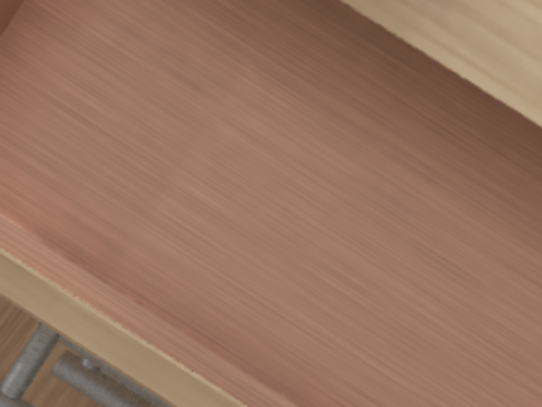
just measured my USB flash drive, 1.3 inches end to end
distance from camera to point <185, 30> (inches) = 38.5
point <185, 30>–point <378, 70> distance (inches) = 2.5
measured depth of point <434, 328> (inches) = 38.1
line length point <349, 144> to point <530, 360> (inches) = 3.6
